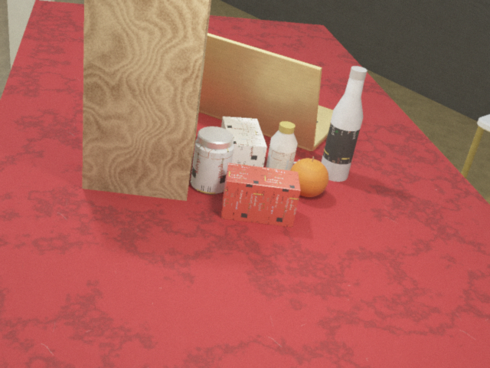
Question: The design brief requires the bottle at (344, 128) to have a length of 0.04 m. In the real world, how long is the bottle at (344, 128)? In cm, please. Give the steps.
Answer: Depth ≈ 122.0 cm
Edges: (331, 180), (359, 66)
Apparent span = √((359 - 331)² + (180 - 66)²) = 117 px
Focal length ≈ 620 px
Actual span = depth × apparent span / focal length = 122.0 × 117 / 620 = 23.0 cm
